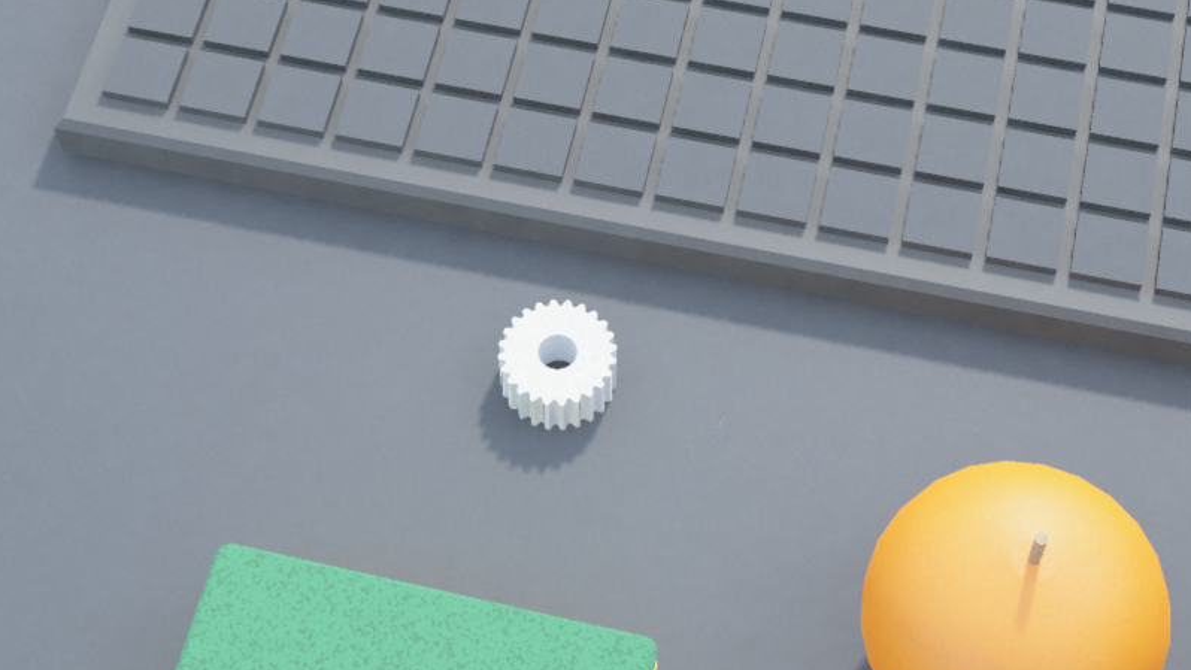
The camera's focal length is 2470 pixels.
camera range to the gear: 0.554 m
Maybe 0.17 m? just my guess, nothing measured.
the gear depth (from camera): 0.554 m
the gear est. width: 0.025 m
